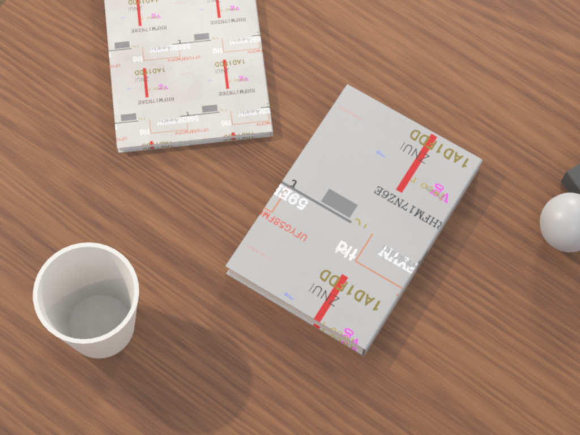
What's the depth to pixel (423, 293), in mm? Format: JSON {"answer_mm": 1054}
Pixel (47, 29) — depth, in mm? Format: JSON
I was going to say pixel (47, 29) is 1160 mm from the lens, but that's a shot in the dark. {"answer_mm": 1132}
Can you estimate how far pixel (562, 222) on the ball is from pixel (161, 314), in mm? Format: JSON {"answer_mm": 318}
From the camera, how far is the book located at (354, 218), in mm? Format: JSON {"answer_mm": 1054}
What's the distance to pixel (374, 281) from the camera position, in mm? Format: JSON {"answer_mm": 1036}
